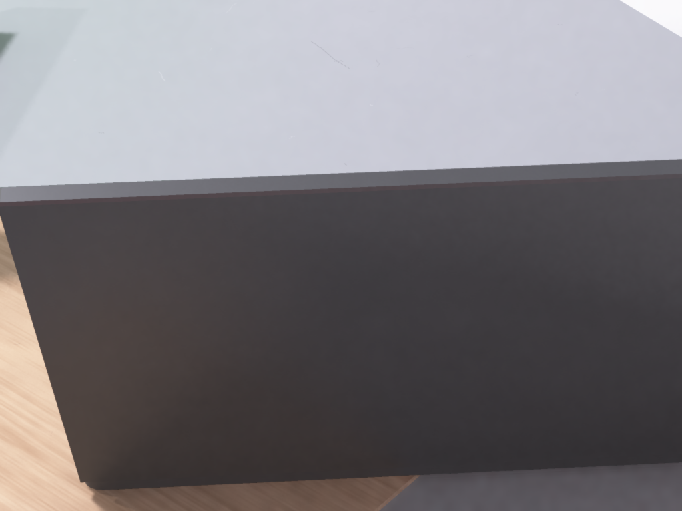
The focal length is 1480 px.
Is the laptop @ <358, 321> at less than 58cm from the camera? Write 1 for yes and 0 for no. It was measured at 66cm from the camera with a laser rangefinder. 0
